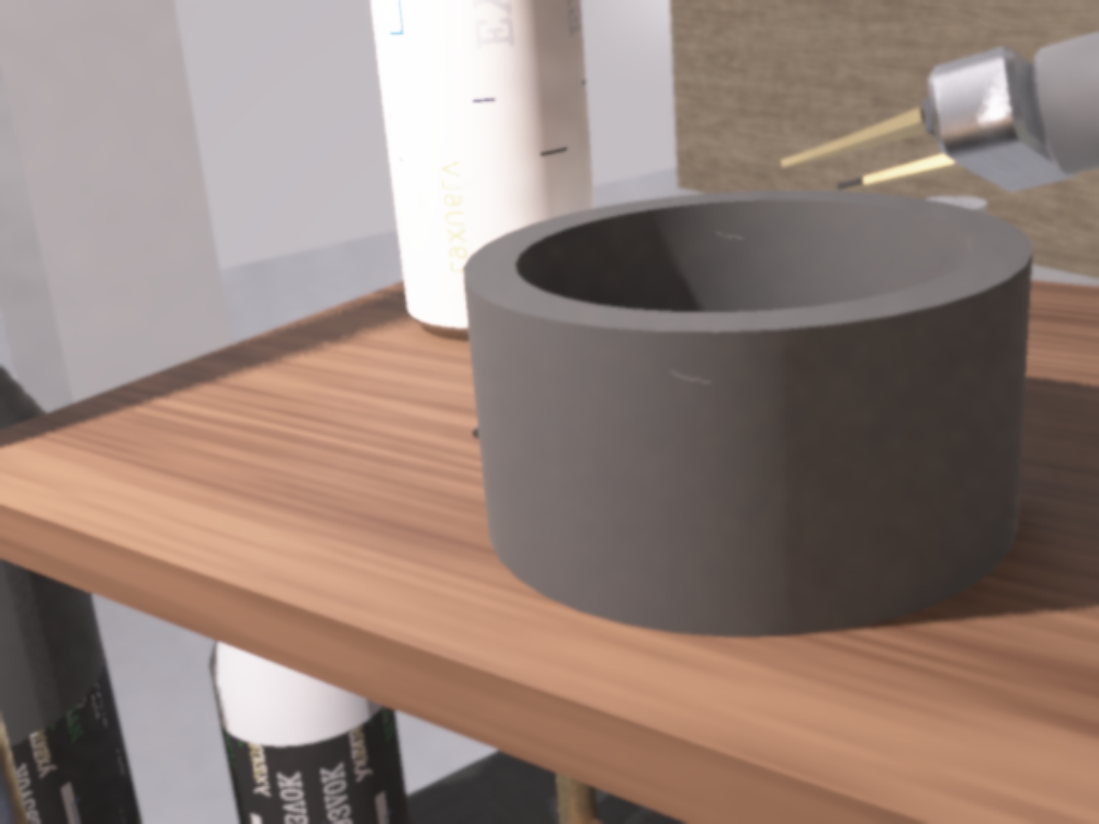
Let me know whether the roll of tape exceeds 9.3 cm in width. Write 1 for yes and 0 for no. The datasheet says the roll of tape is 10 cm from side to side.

1

